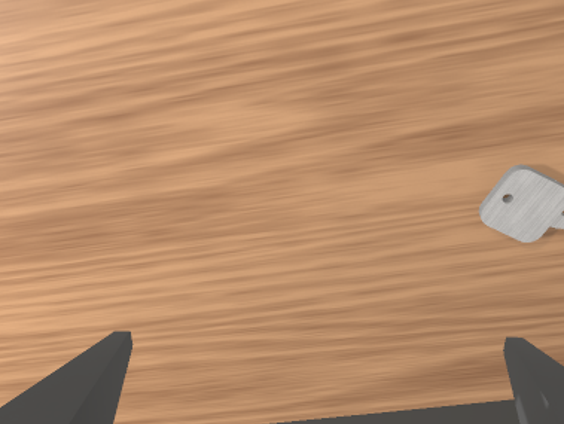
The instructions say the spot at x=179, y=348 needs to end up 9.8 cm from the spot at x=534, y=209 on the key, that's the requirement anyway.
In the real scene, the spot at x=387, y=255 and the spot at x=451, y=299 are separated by 3.6 cm, point to point.
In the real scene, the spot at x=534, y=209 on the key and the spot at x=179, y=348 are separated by 16.4 cm, point to point.
